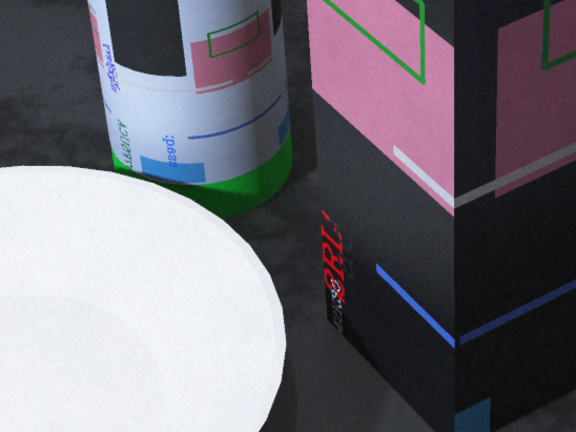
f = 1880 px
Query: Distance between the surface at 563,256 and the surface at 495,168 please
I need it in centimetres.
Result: 4.6
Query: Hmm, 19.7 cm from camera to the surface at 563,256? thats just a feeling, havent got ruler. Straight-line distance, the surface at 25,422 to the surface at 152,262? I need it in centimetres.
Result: 6.4
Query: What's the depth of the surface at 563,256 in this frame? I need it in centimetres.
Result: 48.8
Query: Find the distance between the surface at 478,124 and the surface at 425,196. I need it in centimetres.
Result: 3
